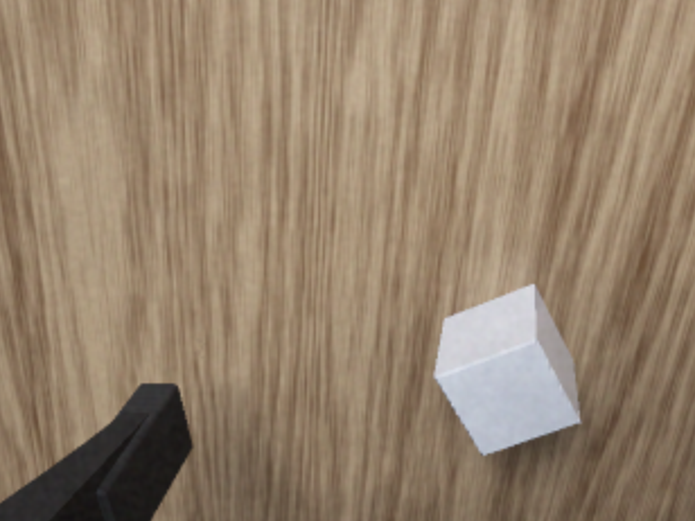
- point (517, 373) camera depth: 133 mm
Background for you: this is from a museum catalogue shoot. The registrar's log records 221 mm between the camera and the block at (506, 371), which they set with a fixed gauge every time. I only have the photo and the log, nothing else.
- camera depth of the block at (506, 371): 221 mm
